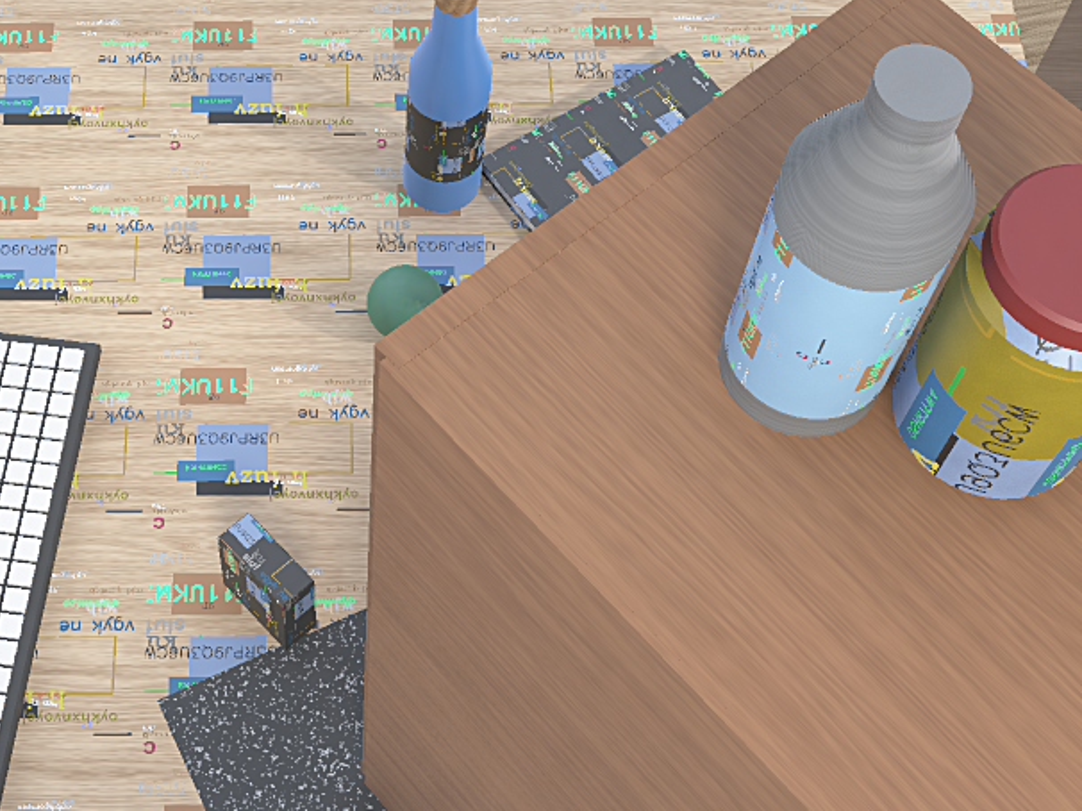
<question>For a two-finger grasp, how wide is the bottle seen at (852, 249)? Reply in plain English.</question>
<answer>In reality, the bottle seen at (852, 249) is 6.2 cm wide.</answer>
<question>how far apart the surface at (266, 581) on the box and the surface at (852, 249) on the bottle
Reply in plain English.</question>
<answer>Straight-line distance, the surface at (266, 581) on the box to the surface at (852, 249) on the bottle: 65.9 cm.</answer>
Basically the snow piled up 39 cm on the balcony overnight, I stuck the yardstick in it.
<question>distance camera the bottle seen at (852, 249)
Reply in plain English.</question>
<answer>The range from the camera to the bottle seen at (852, 249) is 61 cm.</answer>
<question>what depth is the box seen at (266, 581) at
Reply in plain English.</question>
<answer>The box seen at (266, 581) has a depth from the camera of 121.1 cm.</answer>
